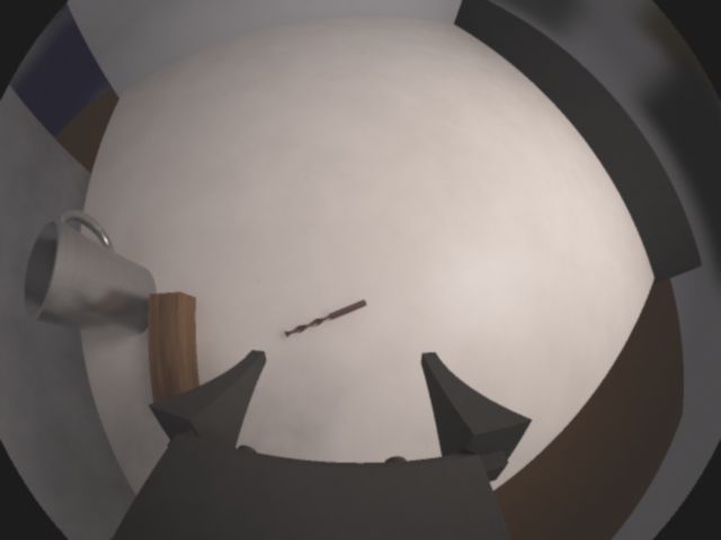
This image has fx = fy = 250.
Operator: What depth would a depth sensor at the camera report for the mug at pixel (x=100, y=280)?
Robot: 9.7 cm
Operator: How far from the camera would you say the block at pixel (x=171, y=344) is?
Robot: 13.1 cm
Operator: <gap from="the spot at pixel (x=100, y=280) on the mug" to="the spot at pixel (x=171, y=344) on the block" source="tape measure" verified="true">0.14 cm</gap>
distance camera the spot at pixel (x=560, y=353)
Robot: 17.8 cm
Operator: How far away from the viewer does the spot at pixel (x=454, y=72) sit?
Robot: 29.2 cm
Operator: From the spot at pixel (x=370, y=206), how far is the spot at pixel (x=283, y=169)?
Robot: 8.7 cm
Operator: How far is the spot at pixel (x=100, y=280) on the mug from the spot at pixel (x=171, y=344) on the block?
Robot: Roughly 6.8 cm. The 0.14 cm figure must have the wrong number or unit.
